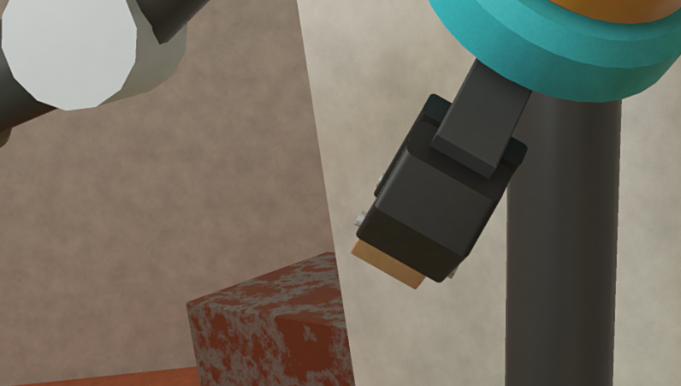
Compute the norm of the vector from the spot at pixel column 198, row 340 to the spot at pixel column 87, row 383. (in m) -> 1.462
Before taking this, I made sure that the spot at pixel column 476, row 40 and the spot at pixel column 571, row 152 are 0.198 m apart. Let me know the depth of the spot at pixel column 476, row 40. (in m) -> 0.28
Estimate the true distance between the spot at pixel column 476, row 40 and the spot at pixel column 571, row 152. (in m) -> 0.198
